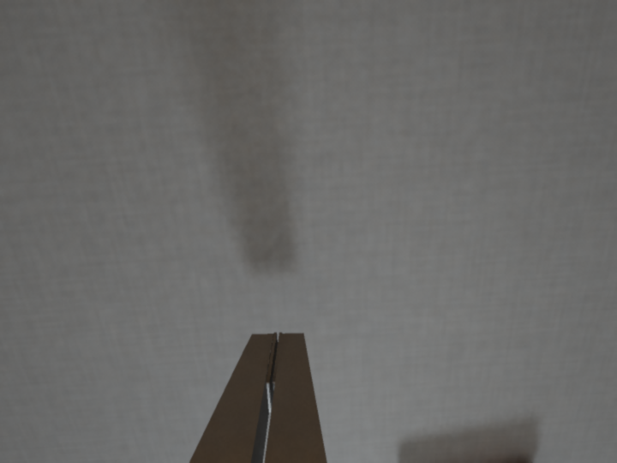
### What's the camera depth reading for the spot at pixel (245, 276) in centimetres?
10.1 cm.

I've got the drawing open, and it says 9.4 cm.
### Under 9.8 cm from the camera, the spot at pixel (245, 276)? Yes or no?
Yes.

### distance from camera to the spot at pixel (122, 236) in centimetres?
8.9 cm.

